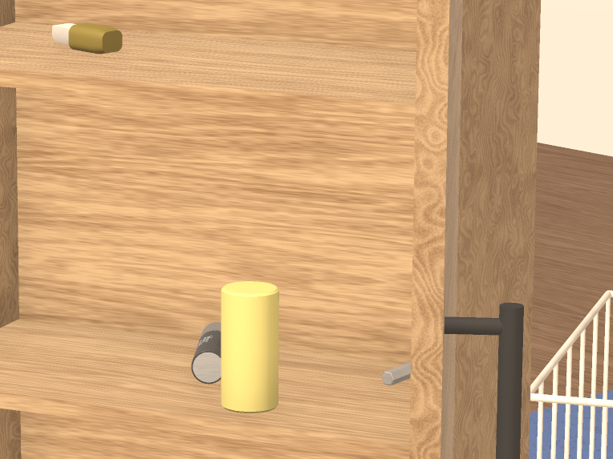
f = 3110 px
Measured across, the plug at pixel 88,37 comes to 2 centimeters.
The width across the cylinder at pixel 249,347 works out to 3 centimeters.
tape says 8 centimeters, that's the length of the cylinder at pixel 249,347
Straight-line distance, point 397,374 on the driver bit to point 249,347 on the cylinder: 12 centimeters.
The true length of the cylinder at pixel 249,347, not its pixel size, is 8 centimeters.
